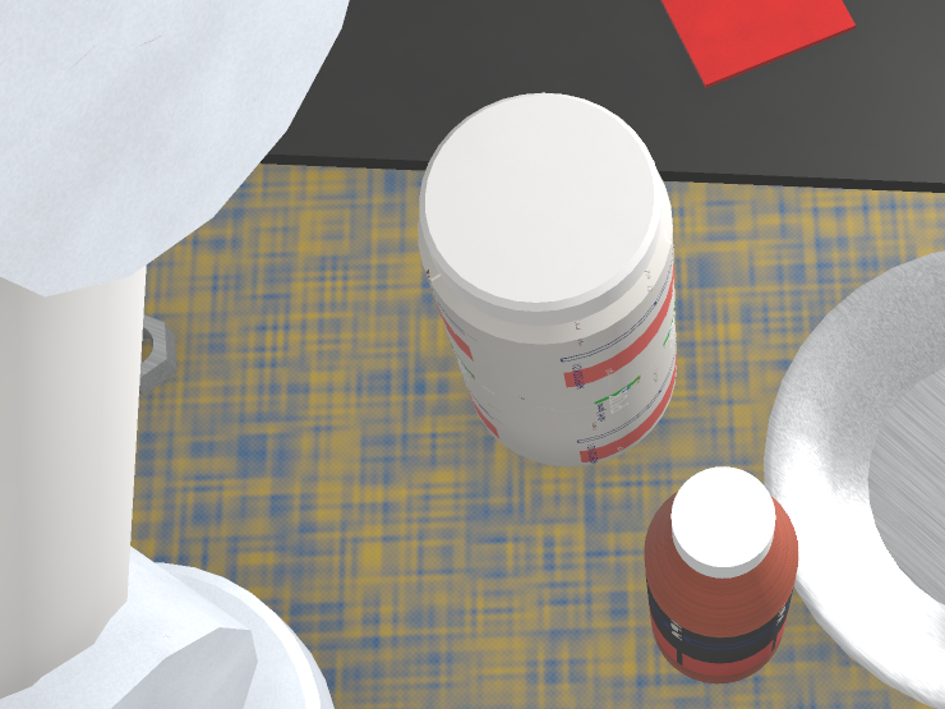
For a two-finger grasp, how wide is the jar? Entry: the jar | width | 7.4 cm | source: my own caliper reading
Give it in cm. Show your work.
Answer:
Real size = 7.4 cm (your figure)
No estimate is needed, so the answer is 7.4 cm.
